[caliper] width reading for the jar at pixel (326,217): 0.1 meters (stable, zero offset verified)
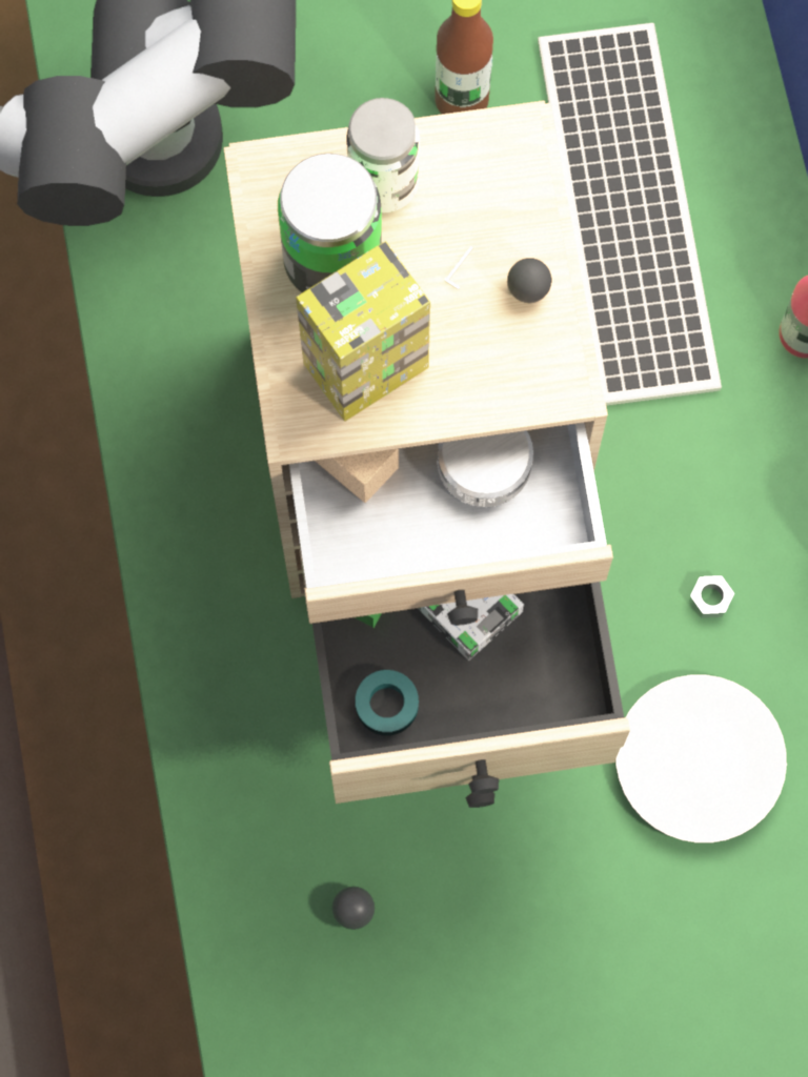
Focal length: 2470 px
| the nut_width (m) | 0.04 |
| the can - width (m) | 0.09 |
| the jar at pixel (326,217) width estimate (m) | 0.1 |
